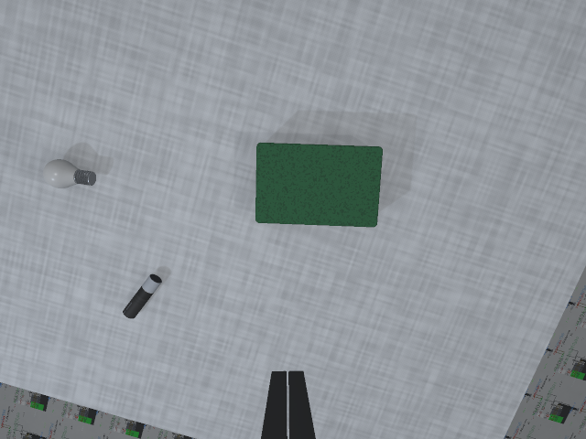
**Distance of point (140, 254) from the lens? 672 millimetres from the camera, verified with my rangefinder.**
672 millimetres

